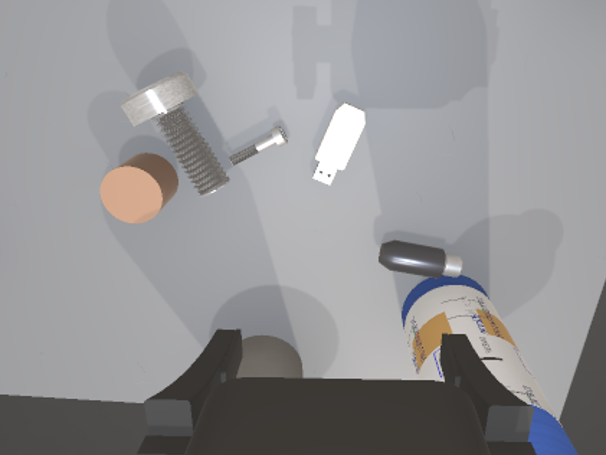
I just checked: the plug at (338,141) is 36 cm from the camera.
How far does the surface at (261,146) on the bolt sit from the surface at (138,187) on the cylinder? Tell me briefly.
I get 9.2 cm.
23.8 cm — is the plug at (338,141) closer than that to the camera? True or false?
False.
